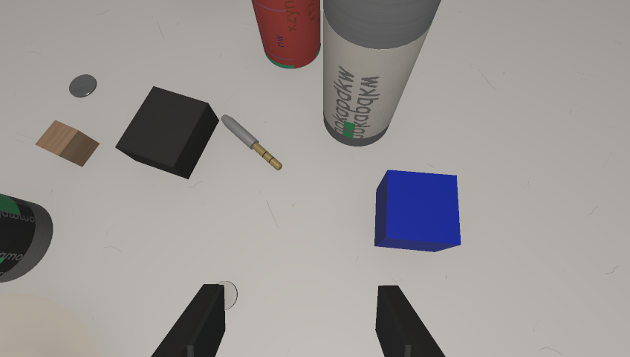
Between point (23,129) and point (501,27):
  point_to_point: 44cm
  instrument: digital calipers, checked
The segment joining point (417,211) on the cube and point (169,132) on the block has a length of 18.3cm.
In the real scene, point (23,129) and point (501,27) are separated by 44cm, point to point.
